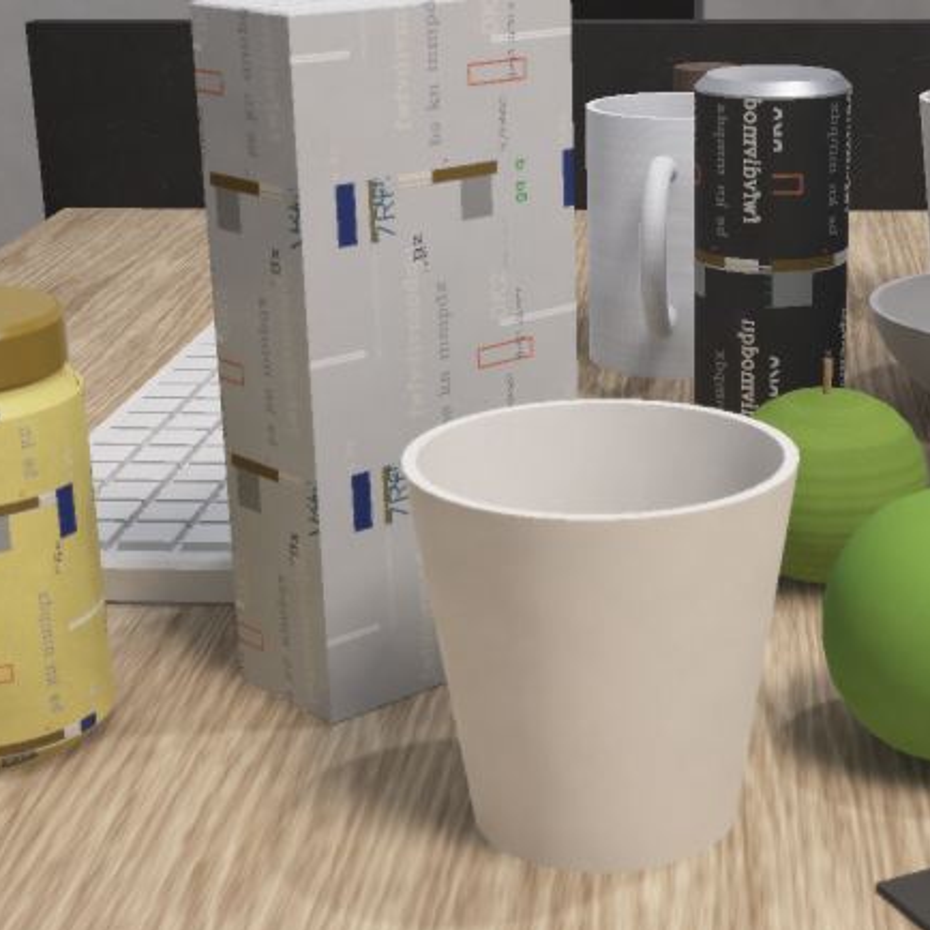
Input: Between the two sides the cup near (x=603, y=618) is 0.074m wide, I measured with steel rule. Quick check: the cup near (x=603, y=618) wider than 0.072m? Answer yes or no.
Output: Yes.
